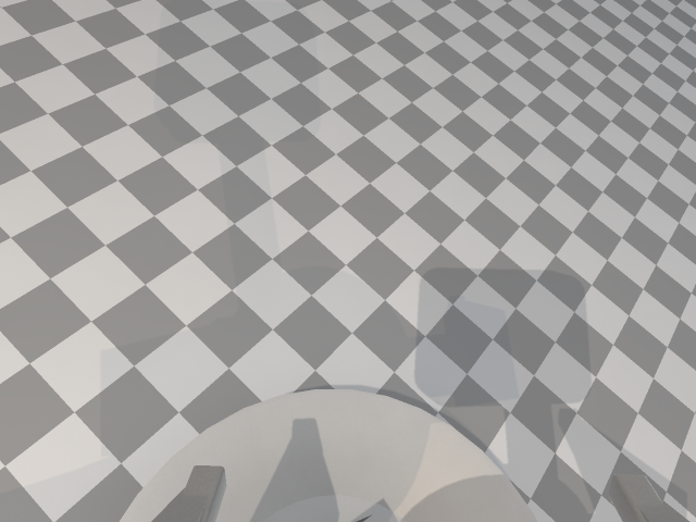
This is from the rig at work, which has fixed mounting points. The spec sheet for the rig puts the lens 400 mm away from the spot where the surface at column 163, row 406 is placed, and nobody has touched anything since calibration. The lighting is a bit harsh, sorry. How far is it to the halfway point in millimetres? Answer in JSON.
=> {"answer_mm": 200}
